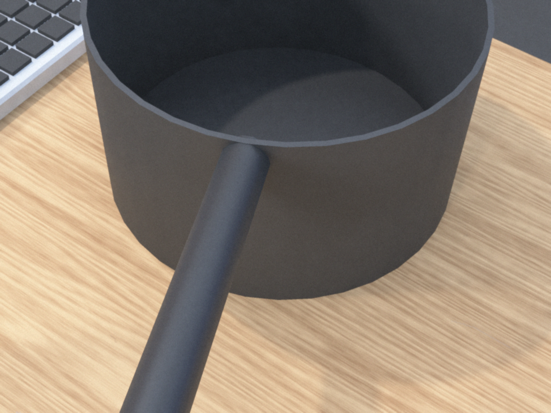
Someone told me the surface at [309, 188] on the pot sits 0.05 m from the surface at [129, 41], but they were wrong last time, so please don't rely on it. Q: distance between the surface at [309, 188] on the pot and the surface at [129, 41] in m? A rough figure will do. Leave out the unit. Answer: 0.17
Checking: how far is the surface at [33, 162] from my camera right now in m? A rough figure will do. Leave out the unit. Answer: 0.58
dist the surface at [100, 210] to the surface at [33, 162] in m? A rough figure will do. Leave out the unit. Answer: 0.05
